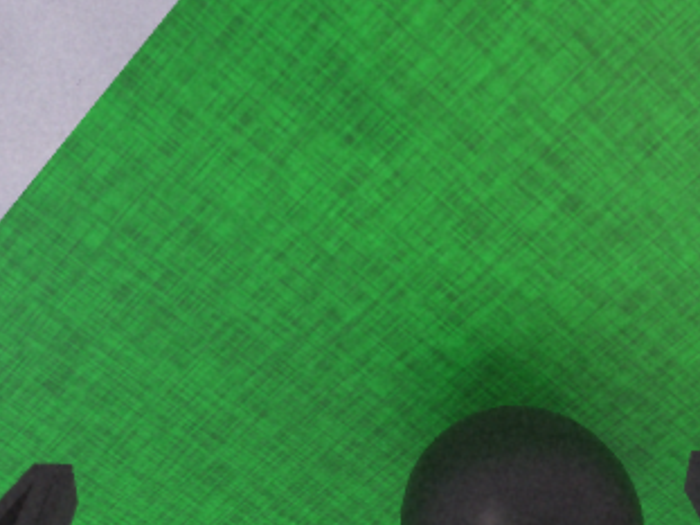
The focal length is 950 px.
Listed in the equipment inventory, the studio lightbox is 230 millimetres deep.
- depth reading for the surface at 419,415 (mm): 291
